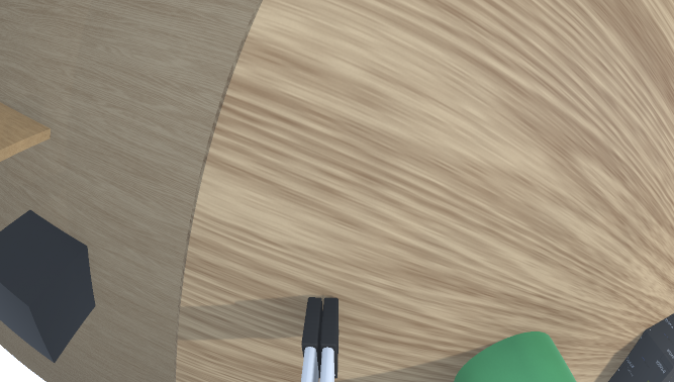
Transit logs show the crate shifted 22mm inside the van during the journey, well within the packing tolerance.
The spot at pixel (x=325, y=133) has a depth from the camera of 101mm.
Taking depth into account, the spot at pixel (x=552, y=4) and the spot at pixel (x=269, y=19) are 101mm apart.
